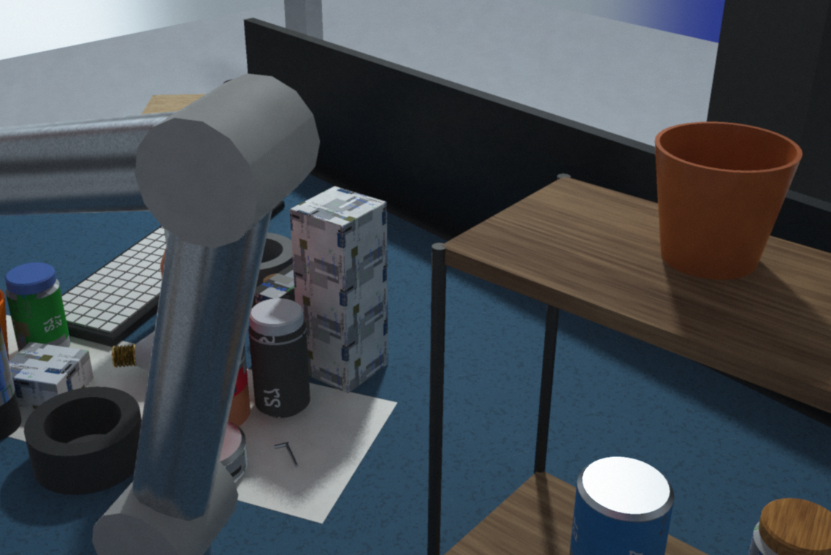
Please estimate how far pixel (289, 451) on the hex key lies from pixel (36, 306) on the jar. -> ~0.352 m.
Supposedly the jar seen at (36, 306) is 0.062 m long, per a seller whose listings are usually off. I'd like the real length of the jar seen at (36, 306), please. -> ~0.094 m.
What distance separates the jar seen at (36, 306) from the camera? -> ~1.107 m.
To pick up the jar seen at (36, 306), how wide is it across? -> ~0.058 m.
